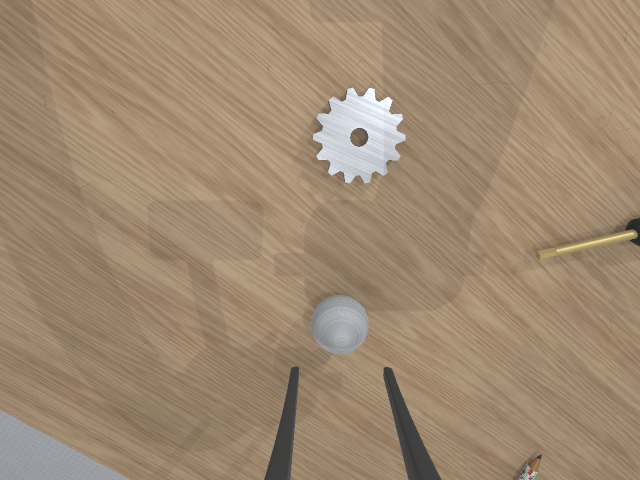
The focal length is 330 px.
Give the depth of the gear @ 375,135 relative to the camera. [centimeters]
About 18.3 cm.

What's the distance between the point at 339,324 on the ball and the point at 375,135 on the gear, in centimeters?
About 10.7 cm.

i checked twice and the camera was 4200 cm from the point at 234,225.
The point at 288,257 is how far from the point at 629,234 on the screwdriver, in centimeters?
About 20.6 cm.

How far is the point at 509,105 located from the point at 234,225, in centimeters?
About 17.5 cm.

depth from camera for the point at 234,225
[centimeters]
I think there's been a mix-up: it looks like 20.9 cm, not 4200 cm.

